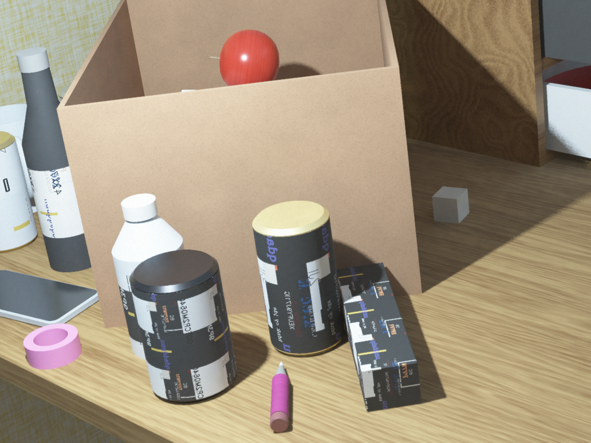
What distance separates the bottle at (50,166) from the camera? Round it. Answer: Estimated at 49 inches.
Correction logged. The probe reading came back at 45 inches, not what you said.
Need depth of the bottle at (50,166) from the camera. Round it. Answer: The camera is 45 inches from the bottle at (50,166).
